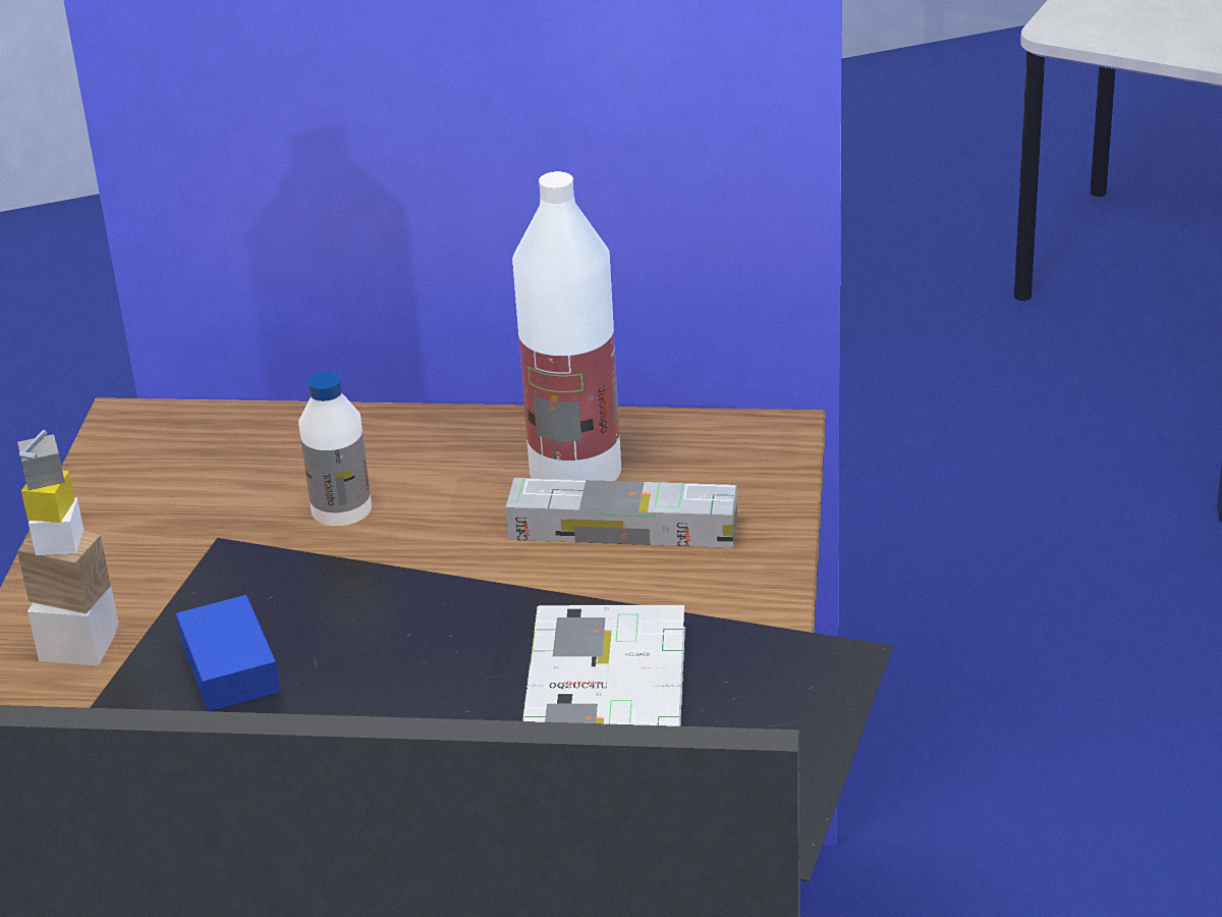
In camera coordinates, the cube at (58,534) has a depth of 6.8 feet.
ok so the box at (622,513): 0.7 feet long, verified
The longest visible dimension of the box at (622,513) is 0.7 feet.
